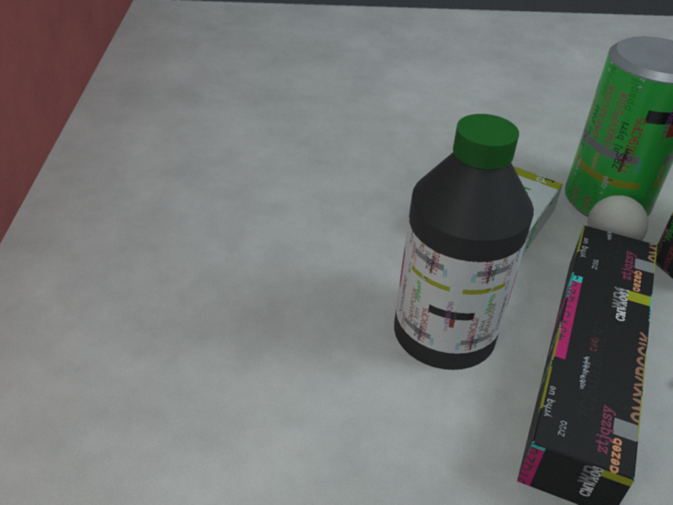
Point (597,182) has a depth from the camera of 489 millimeters.
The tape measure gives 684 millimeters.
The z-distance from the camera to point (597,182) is 684 millimeters.
